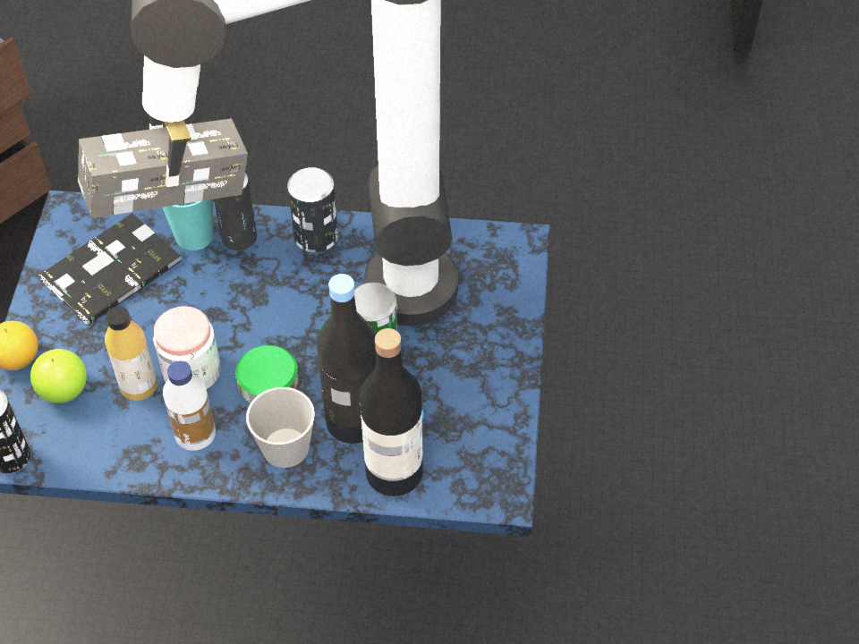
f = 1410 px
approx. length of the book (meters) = 0.17
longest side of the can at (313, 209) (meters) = 0.13
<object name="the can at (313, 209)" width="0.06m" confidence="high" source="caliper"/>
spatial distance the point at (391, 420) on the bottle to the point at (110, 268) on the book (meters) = 0.55
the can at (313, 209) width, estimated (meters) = 0.06
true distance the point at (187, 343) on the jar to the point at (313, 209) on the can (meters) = 0.26
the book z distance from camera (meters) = 1.93
